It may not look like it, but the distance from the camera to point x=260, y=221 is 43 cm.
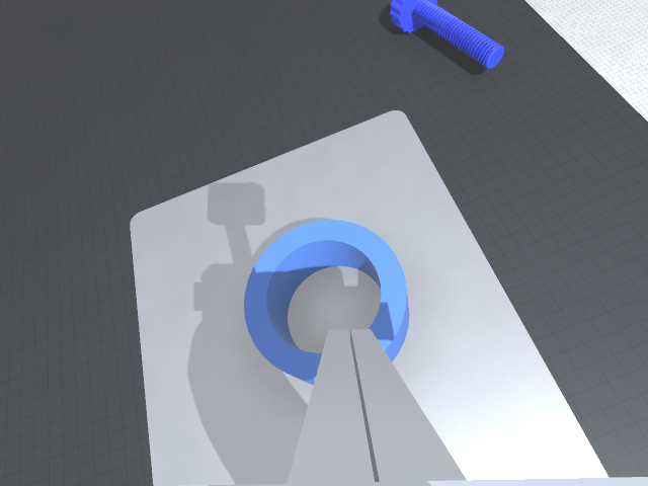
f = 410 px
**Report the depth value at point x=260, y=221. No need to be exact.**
43 cm.

